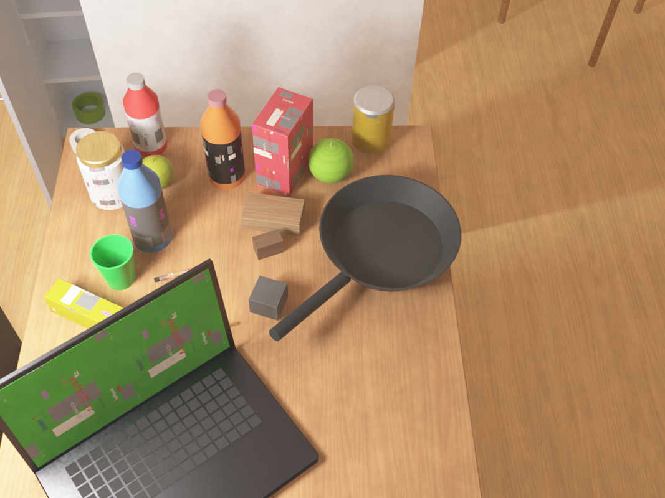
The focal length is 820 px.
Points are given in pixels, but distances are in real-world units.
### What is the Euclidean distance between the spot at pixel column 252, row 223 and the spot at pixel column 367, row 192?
212 millimeters

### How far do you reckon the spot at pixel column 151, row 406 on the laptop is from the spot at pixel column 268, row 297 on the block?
243 millimeters

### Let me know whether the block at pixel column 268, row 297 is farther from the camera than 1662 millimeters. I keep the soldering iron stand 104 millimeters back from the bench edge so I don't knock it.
no

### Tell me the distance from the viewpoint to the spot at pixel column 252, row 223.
1406 millimeters

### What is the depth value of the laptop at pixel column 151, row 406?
1216 millimeters

